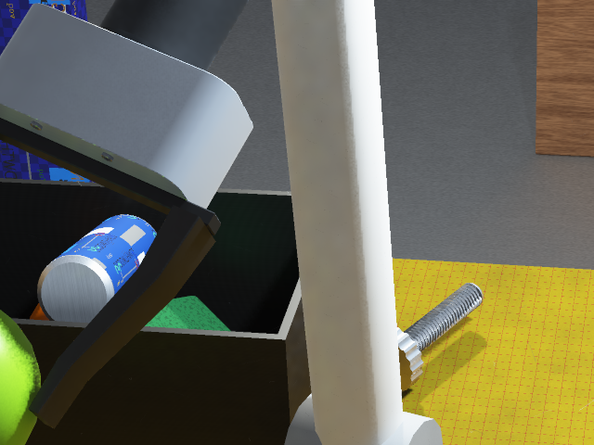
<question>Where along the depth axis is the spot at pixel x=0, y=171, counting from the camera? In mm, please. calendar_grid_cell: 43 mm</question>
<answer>2999 mm.</answer>
